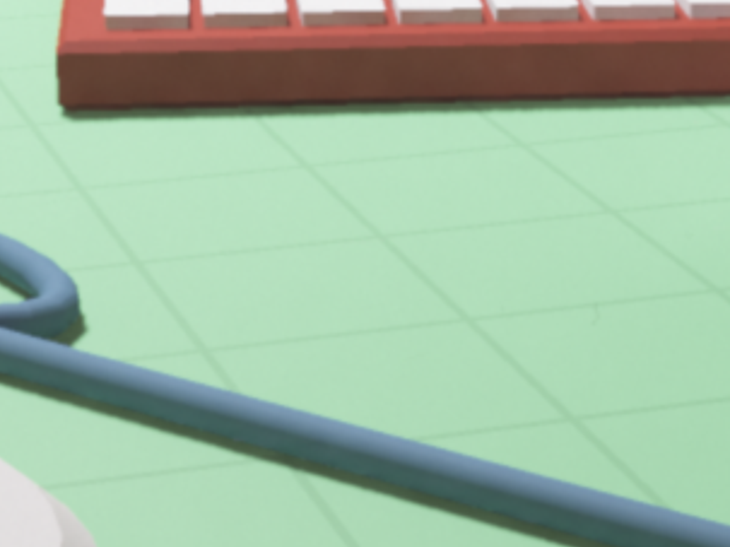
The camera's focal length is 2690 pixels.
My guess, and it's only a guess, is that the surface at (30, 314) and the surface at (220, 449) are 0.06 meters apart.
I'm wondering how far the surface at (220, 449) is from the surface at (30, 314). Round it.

It comes to 0.05 meters.

